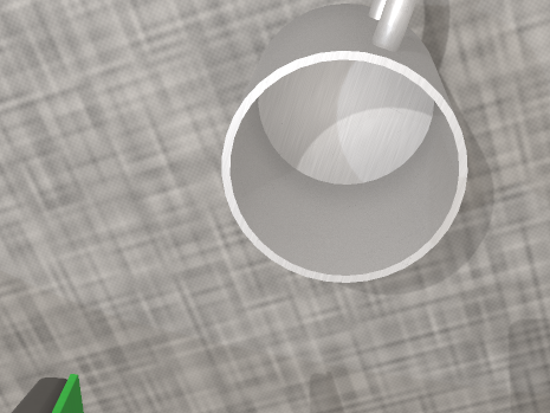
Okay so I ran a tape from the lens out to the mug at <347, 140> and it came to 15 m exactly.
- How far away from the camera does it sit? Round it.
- That 15 m doesn't fit this picture. I'd estimate 15 inches.
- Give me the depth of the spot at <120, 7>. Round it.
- 15 inches
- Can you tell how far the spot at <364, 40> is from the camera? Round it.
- 11 inches
